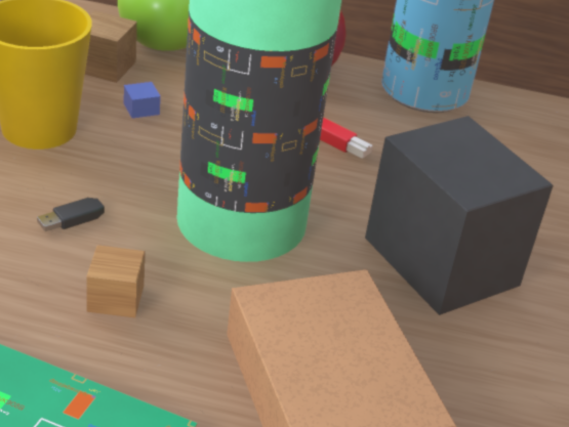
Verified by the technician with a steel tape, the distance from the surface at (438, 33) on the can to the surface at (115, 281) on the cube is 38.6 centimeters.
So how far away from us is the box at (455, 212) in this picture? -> 69.3 centimeters from the camera.
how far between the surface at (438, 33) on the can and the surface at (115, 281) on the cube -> I'll go with the given 38.6 centimeters.
